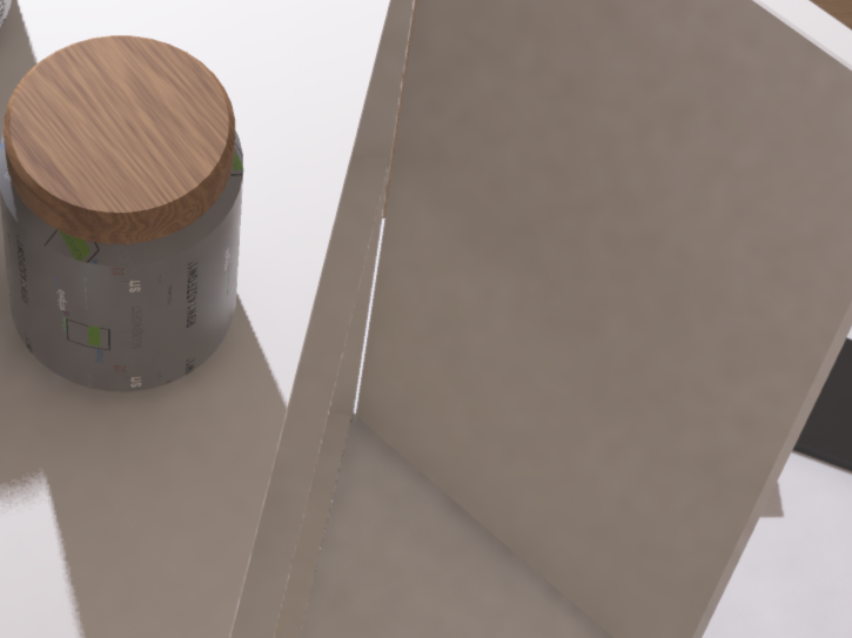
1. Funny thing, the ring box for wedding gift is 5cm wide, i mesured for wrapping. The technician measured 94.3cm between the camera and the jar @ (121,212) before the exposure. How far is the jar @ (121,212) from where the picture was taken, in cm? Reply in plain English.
The depth of the jar @ (121,212) is 94.3 cm.
